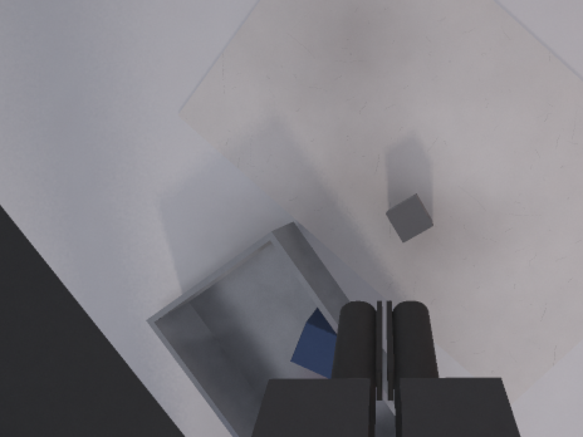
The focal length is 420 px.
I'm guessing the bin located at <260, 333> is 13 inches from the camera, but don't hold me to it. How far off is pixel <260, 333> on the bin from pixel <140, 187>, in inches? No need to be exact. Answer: 7 inches
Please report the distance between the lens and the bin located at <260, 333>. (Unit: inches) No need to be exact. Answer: 16 inches
